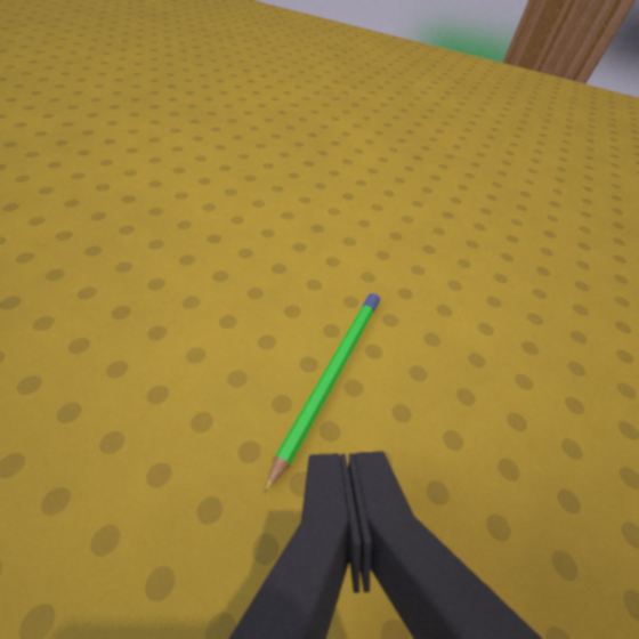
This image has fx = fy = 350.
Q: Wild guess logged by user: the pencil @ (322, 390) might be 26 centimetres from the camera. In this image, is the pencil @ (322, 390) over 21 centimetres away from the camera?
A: no
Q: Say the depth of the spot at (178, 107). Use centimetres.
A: Estimated at 37 centimetres.
